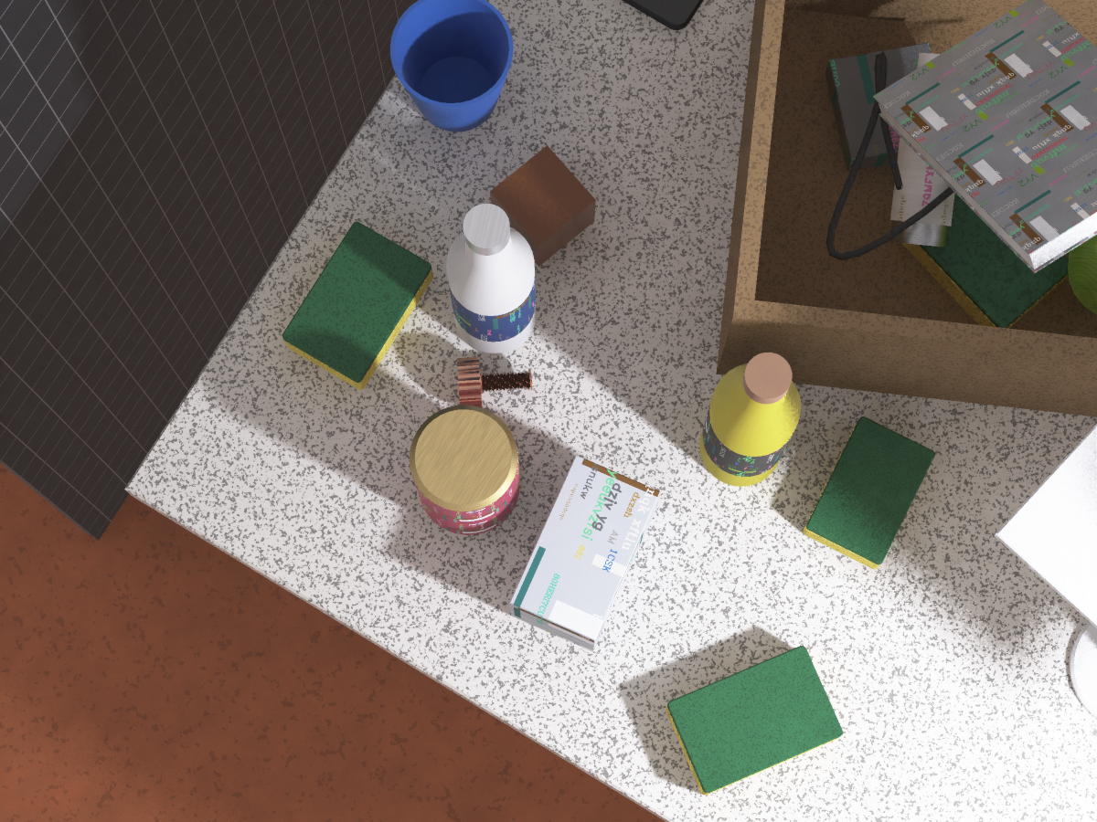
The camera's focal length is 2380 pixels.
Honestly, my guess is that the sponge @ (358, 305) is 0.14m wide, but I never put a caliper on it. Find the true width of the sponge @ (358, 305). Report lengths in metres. 0.07m.
